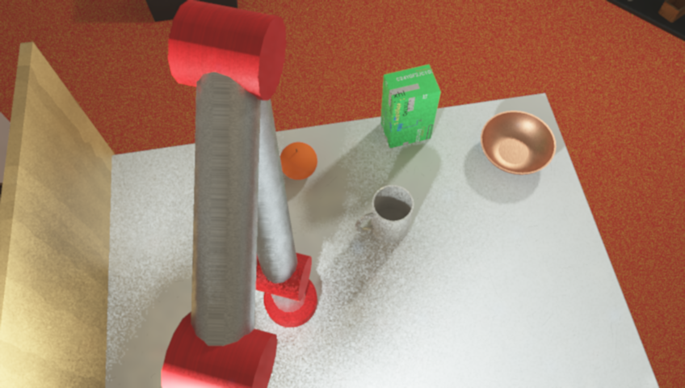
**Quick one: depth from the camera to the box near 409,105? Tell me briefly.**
Approximately 1109 mm.

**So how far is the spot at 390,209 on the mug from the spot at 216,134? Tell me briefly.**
About 705 mm, straight-line.

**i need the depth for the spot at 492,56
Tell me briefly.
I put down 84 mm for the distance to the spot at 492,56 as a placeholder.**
2337 mm.

